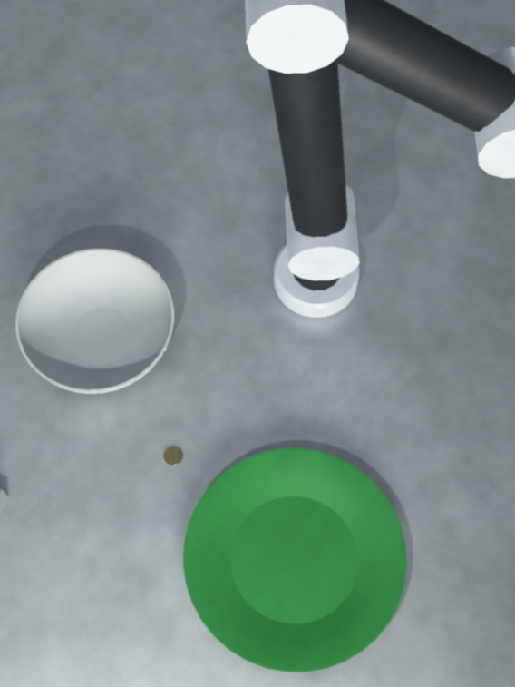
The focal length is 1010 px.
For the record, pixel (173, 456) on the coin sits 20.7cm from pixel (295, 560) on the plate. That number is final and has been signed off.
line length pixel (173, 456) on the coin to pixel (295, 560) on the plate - 20.7cm
